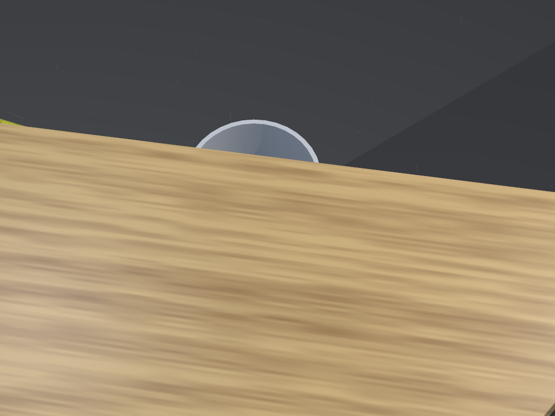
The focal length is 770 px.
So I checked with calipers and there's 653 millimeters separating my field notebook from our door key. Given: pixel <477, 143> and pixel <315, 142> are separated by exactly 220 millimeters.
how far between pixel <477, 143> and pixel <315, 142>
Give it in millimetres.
220 millimeters
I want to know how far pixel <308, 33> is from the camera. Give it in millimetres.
1143 millimeters from the camera.
